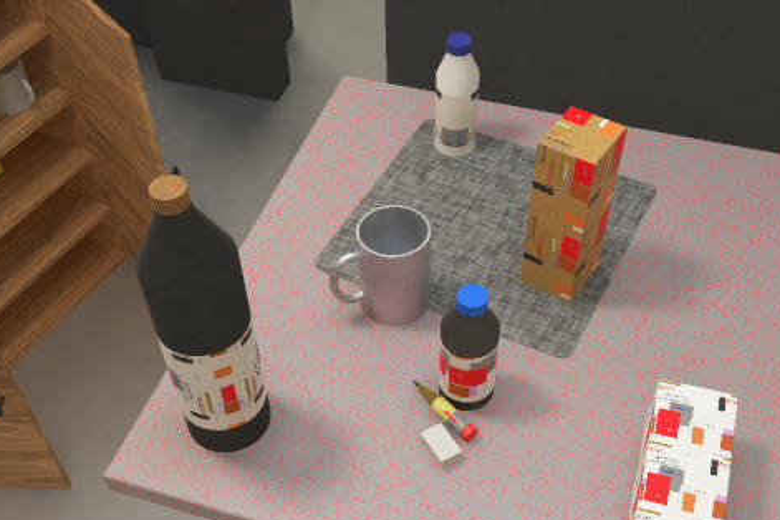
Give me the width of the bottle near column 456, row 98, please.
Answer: 51 mm.
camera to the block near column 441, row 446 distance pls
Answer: 951 mm.
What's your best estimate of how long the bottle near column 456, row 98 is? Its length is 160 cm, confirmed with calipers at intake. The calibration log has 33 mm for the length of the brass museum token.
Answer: Roughly 156 mm. The 160 cm figure must have the wrong number or unit.
